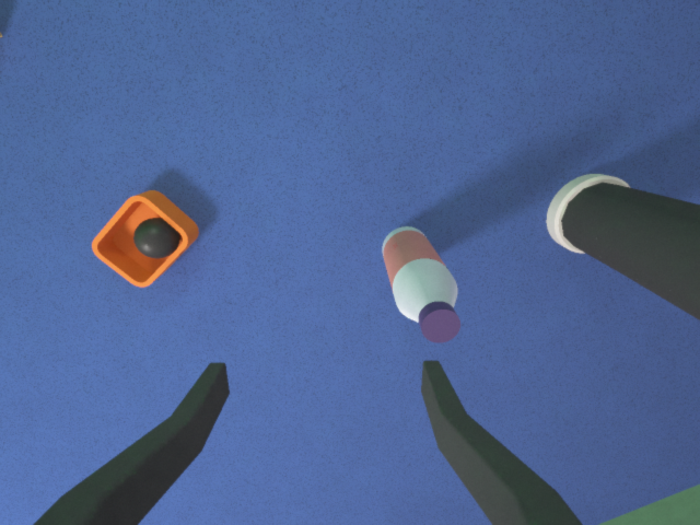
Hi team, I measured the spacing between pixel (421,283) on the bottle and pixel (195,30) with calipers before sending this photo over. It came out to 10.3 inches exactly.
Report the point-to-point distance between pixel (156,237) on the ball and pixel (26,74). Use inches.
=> 6.4 inches.
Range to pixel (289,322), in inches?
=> 14.7 inches.
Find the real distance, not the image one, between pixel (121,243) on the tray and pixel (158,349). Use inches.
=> 4.9 inches.
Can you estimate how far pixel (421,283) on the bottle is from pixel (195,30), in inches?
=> 10.3 inches.
